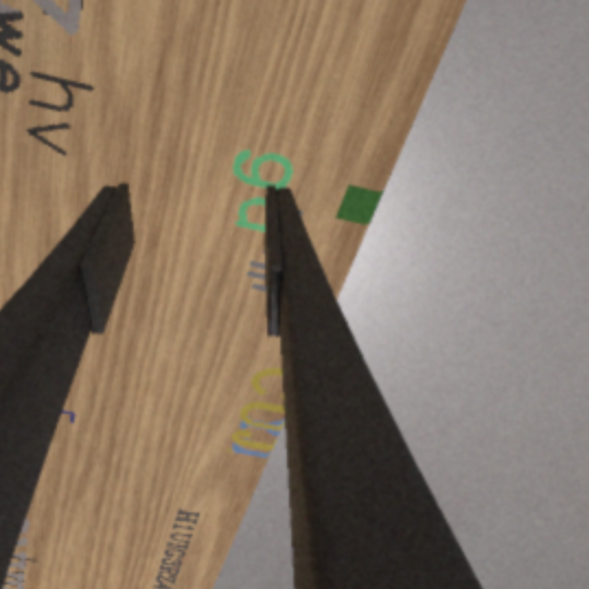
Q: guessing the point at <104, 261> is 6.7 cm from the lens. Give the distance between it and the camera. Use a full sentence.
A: The depth at the point at <104, 261> is 8.1 cm.
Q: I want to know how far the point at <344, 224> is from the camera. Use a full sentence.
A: Seen from the camera, the point at <344, 224> lies at a depth of 15.5 cm.
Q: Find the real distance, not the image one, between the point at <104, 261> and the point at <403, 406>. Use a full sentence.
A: From the point at <104, 261> to the point at <403, 406> it is 134.8 cm.
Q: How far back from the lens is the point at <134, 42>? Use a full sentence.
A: The z-distance from the camera to the point at <134, 42> is 11.5 cm.
